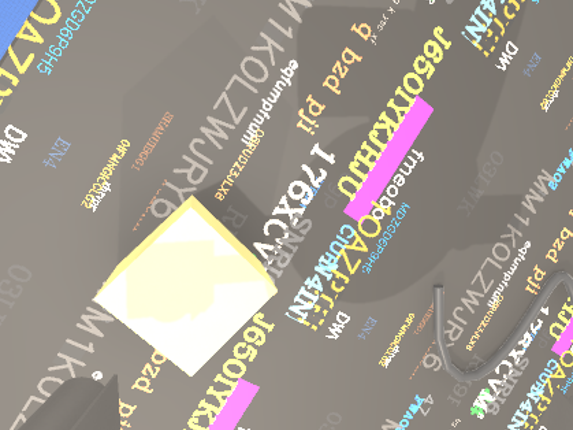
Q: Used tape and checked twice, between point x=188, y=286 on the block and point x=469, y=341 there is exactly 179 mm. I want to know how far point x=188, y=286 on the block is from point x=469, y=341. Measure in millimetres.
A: 179 mm
